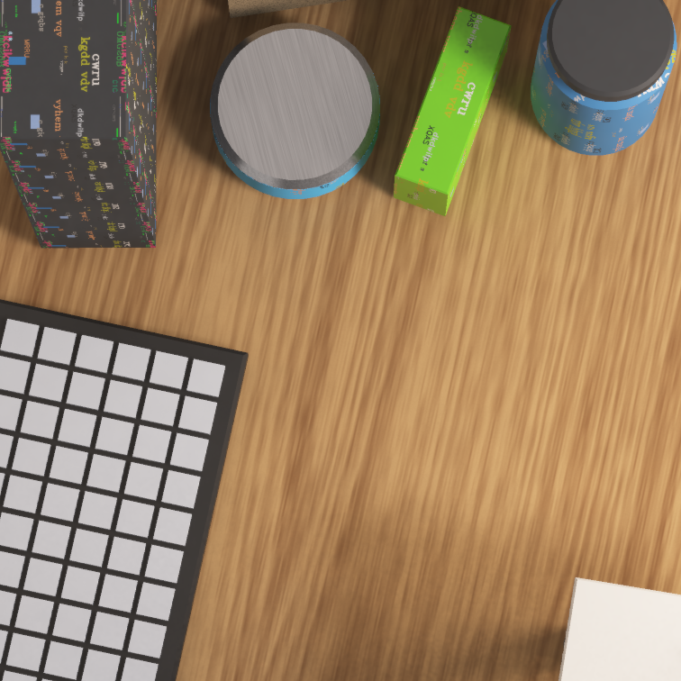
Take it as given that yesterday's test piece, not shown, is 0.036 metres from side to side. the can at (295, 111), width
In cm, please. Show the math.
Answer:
Depth ≈ 211.1 cm
Edge pixels: (210, 110), (379, 110)
Apparent size = 379 - 210 = 169 px
Focal length ≈ 4240 px
True size = depth · apparent size / focal length = 211.1 · 169 / 4240 = 8.4 cm
